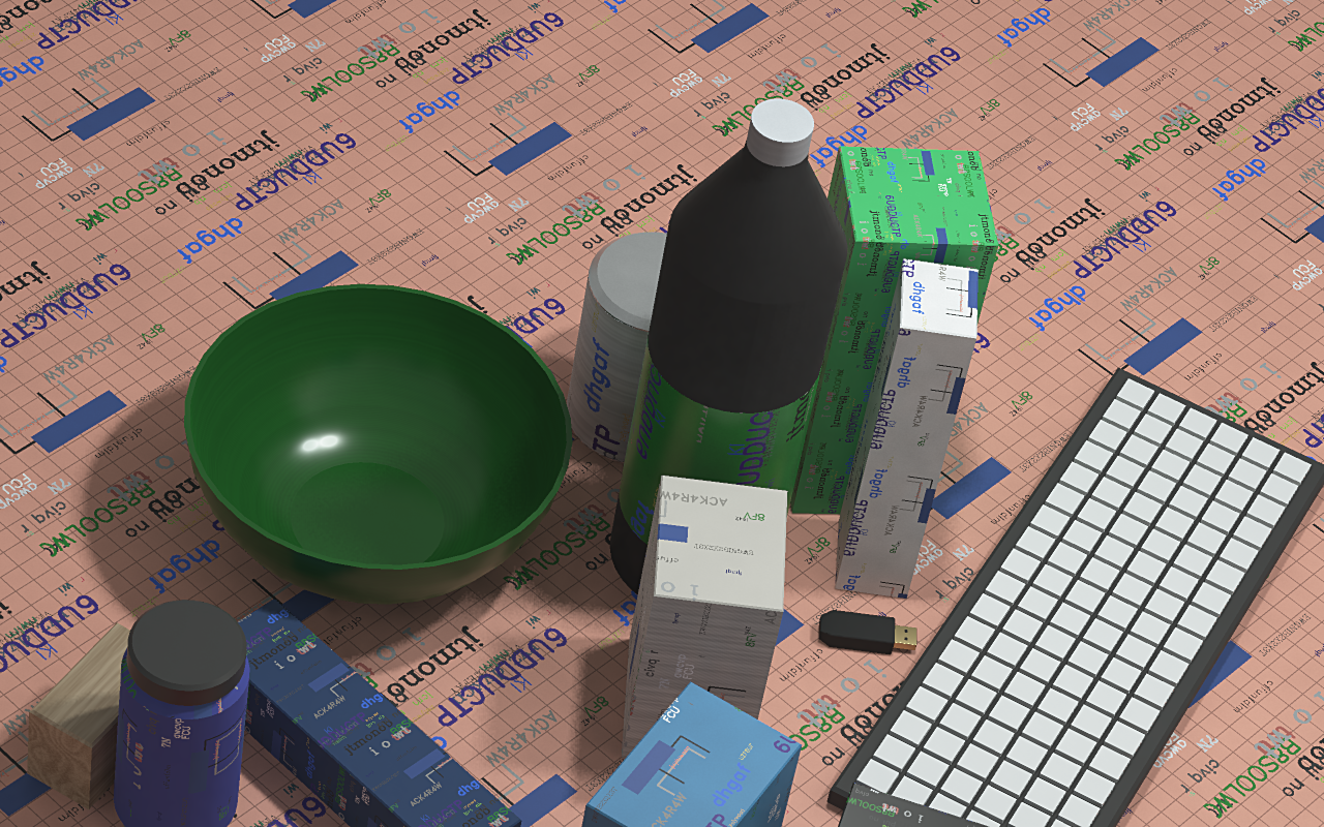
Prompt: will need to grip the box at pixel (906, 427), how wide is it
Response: 0.05 m

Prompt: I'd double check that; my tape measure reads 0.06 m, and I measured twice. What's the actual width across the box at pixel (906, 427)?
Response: 0.06 m

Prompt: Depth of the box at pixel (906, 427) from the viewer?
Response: 2.71 m

